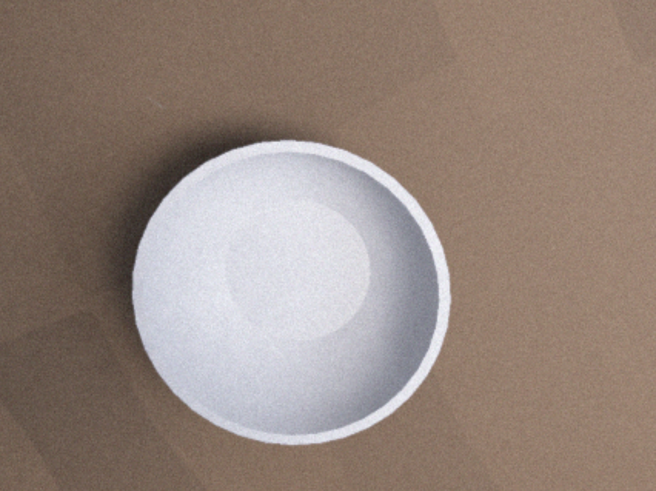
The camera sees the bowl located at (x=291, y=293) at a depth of 9.3 inches.
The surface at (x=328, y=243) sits 9.1 inches from the camera.
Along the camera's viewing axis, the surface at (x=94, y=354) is 9.8 inches out.
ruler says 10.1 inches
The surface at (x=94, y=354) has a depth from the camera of 10.1 inches.
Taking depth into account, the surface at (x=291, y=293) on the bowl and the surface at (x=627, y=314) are 4.4 inches apart.
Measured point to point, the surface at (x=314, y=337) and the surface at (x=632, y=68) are 5.2 inches apart.
